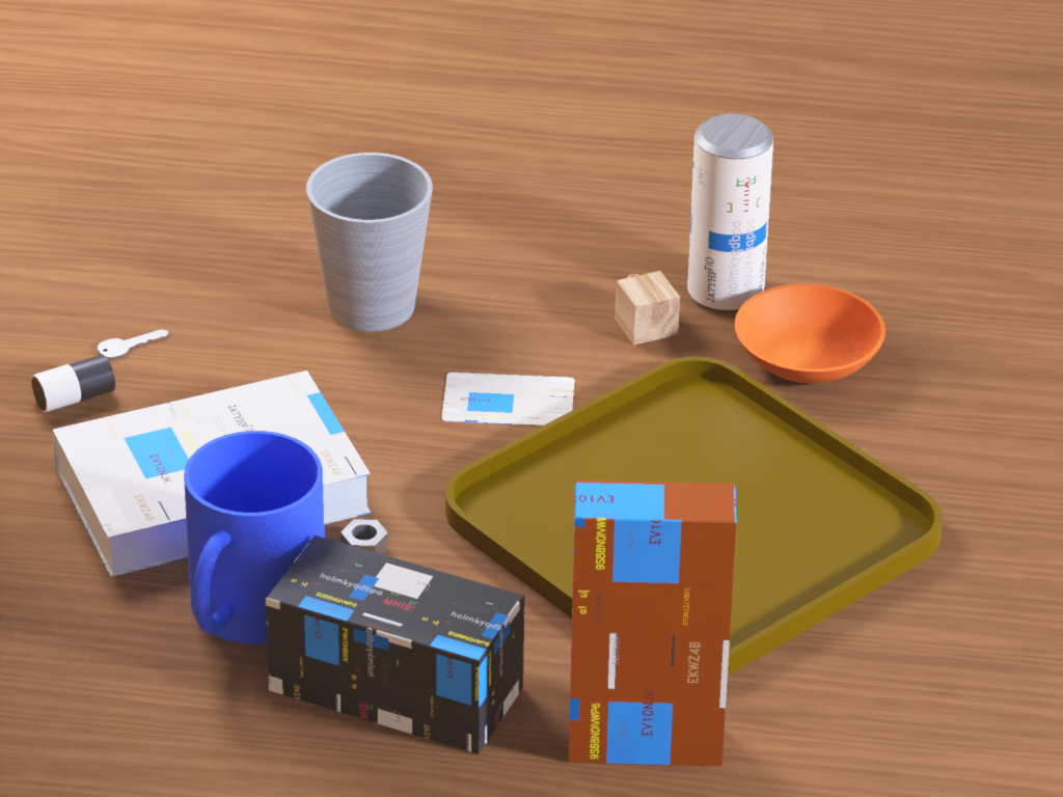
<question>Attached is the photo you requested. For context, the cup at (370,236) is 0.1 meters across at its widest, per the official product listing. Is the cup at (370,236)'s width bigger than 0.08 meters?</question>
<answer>Yes</answer>
